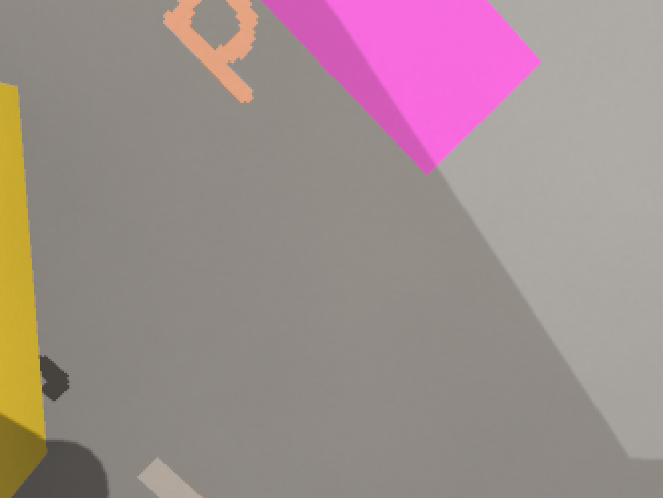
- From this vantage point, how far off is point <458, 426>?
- About 114 mm.
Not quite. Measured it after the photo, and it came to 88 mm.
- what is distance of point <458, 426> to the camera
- 88 mm.
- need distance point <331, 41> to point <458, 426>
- About 40 mm.
